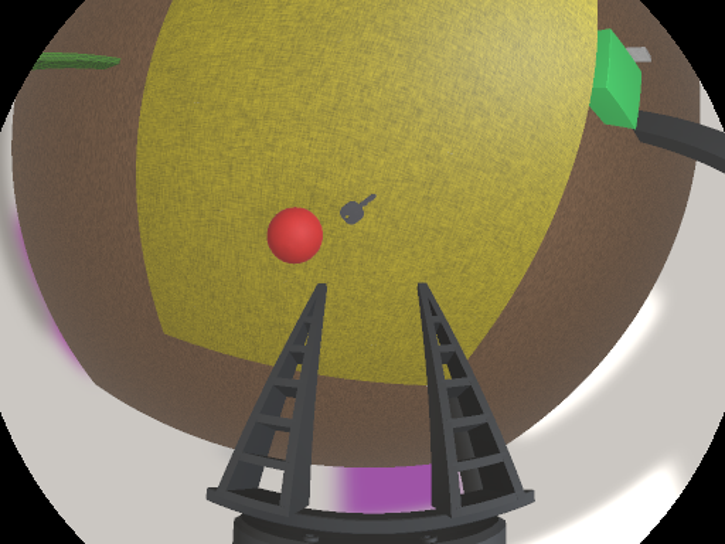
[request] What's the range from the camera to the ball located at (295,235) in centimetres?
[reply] approx. 20.6 centimeters
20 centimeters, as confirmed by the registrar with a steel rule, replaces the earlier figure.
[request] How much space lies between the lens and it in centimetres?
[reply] 20 centimeters
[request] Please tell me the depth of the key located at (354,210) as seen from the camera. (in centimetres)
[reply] approx. 24.2 centimeters
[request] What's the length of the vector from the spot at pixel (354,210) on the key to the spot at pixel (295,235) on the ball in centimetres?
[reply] approx. 7.2 centimeters
